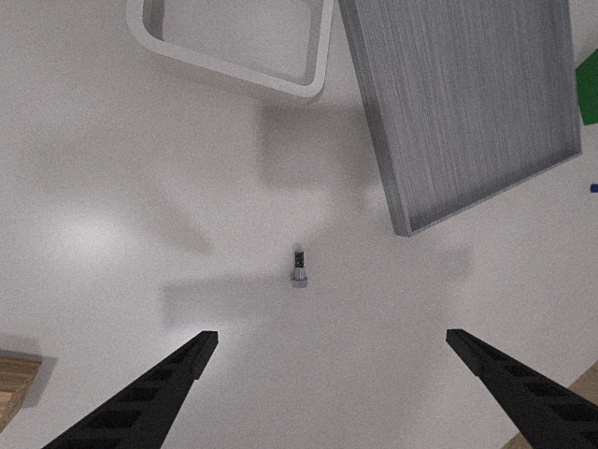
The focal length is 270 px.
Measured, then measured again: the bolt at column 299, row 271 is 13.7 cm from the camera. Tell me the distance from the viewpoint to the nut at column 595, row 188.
23.3 cm
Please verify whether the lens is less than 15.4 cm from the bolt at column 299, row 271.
yes
